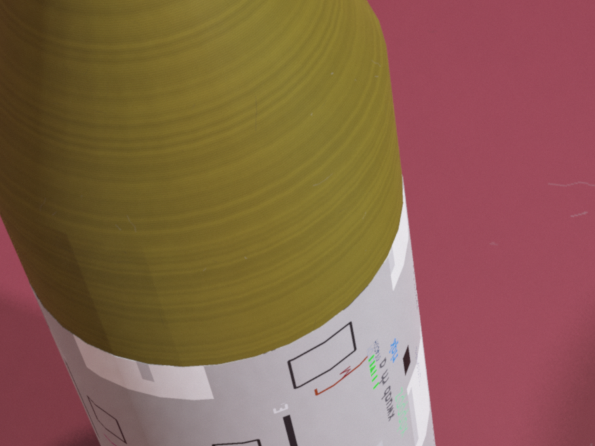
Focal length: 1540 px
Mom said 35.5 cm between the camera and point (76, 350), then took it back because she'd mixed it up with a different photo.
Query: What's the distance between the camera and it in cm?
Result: ~29.3 cm
